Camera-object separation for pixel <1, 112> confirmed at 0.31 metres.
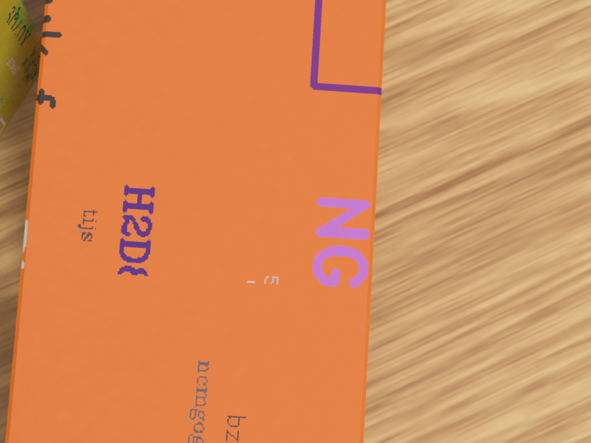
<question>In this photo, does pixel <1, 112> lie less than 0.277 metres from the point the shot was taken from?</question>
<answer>nope</answer>
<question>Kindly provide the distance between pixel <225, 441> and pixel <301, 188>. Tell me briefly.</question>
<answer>Straight line: 0.05 metres.</answer>
